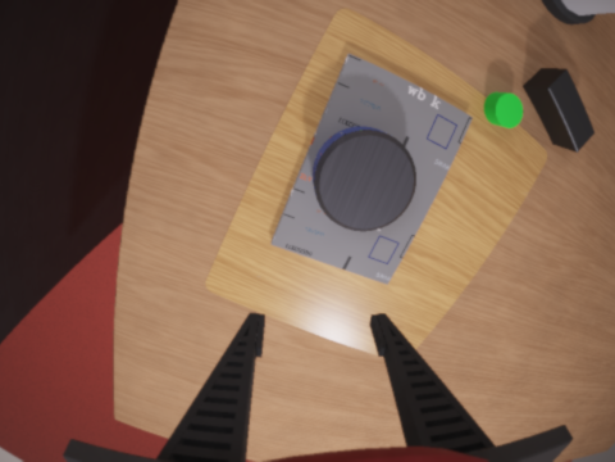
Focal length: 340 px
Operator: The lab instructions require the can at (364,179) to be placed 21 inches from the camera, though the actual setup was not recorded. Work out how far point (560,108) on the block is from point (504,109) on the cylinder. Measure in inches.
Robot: roughly 2.3 inches
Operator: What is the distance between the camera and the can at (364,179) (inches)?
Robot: roughly 10.3 inches
